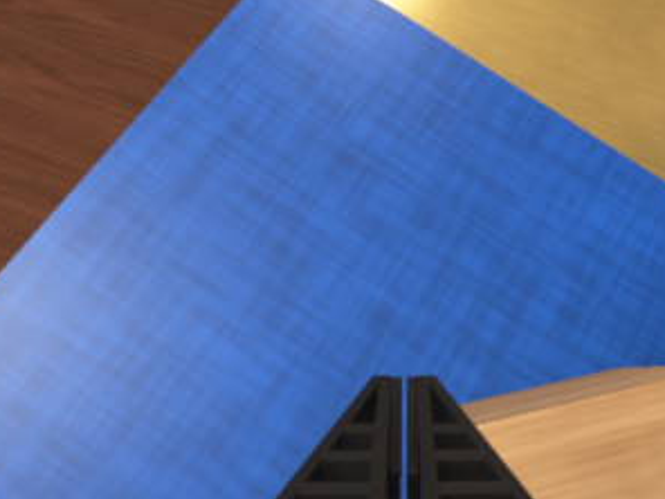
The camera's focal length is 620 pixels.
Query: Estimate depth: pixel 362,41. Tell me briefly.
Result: It's about 32 centimetres away.
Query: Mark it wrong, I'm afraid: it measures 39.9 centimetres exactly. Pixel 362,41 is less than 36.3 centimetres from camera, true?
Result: no
